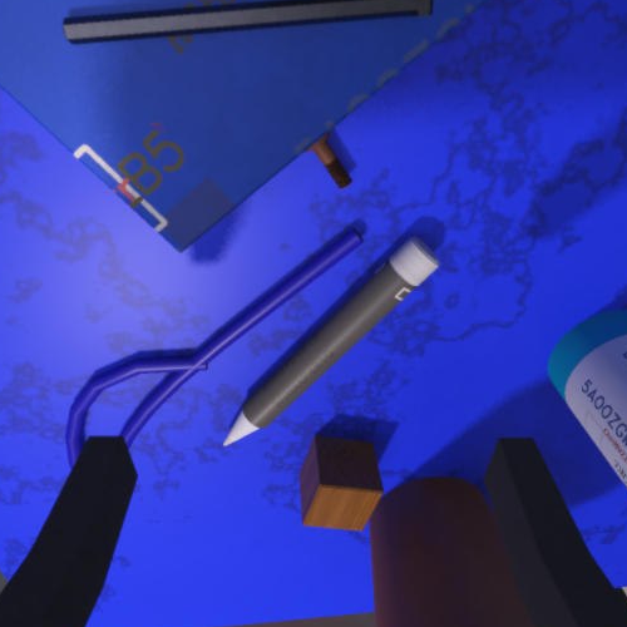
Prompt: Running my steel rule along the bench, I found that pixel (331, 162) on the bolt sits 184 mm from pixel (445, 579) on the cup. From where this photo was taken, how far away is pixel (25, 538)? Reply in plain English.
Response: Pixel (25, 538) is at a depth of 272 mm.

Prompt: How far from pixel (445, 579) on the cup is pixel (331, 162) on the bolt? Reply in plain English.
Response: The distance from pixel (331, 162) on the bolt to pixel (445, 579) on the cup is 184 mm.

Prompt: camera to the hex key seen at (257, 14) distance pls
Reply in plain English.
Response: The camera sees the hex key seen at (257, 14) at a depth of 100 mm.

